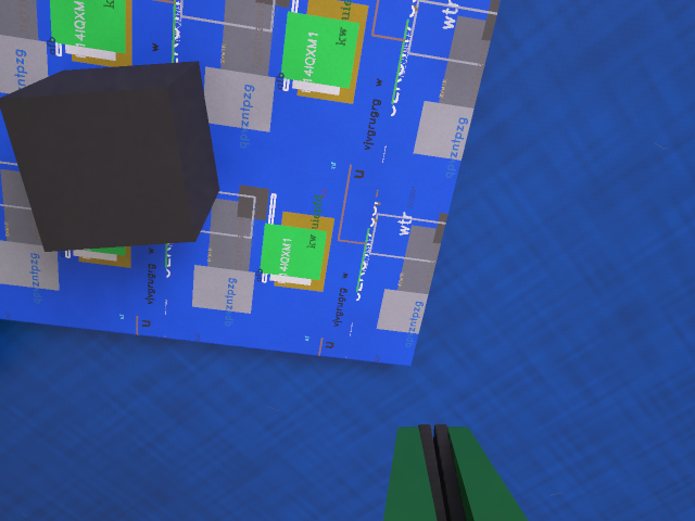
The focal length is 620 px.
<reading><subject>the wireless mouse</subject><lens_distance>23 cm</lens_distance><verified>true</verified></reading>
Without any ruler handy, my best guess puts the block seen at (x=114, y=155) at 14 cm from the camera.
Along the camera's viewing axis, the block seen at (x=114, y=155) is 15 cm out.
